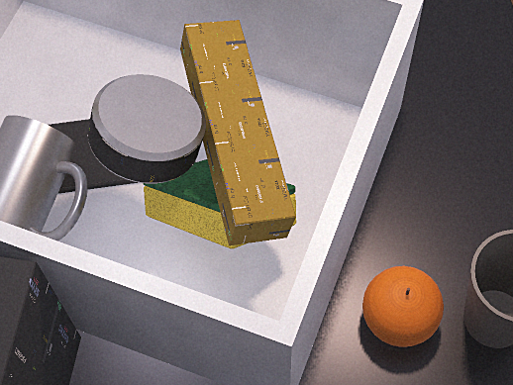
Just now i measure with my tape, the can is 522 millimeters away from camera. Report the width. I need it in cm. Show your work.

Distance from the camera = 52.2 cm, as given
Edge pixels: (91, 115), (201, 142)
Span in the image = √((201 - 91)² + (142 - 115)²) = 113 px
Focal length ≈ 980 px
True span = distance from the camera × span in the image / focal length = 52.2 × 113 / 980 = 6.0 cm
